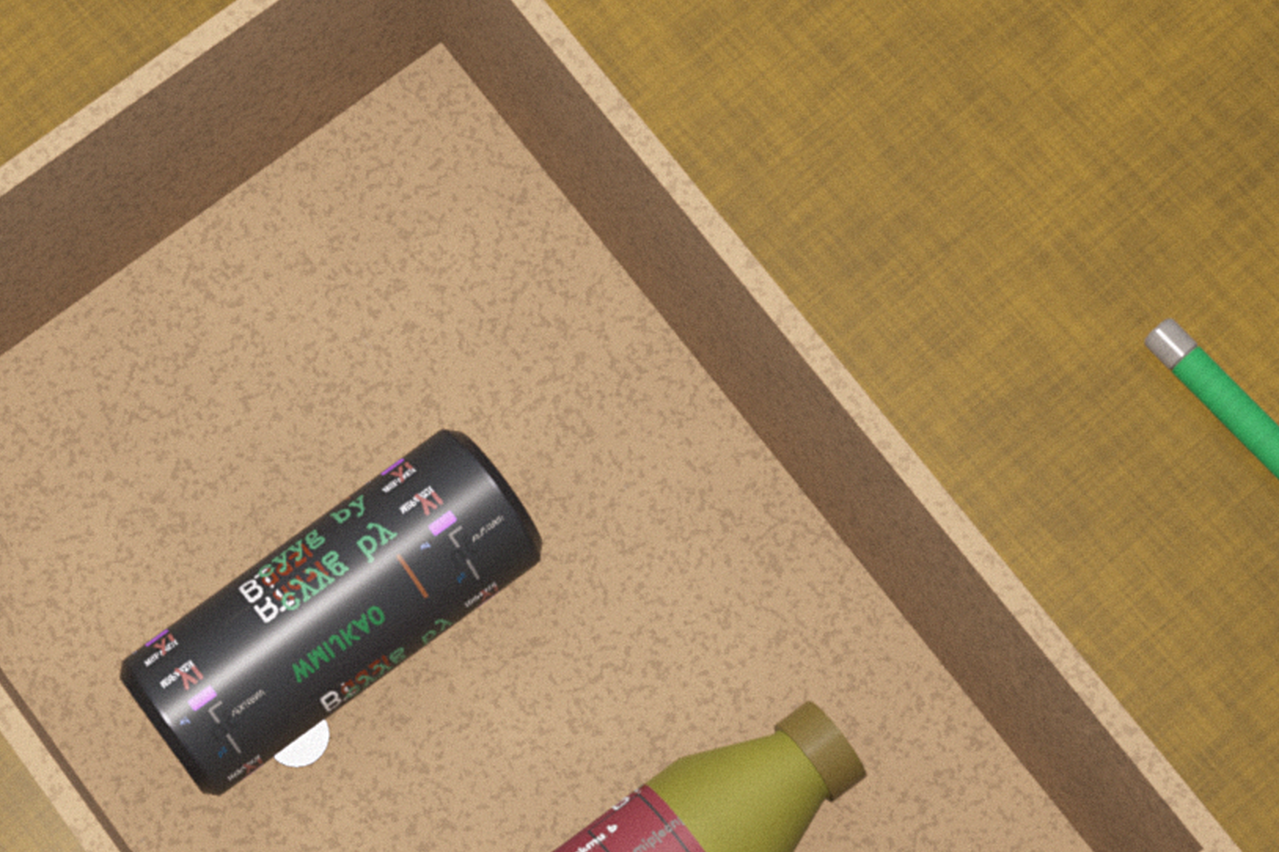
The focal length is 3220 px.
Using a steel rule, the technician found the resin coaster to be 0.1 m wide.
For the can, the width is 0.052 m.
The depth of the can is 0.997 m.
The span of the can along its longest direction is 0.134 m.
